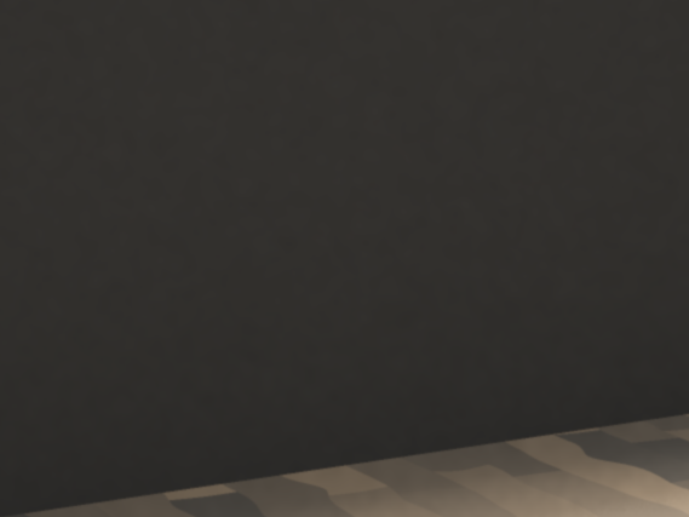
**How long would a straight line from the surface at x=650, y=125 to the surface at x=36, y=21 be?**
0.174 metres

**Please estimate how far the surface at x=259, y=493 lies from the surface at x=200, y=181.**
0.071 metres

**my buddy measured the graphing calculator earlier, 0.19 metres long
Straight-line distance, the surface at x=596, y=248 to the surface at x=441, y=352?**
0.055 metres

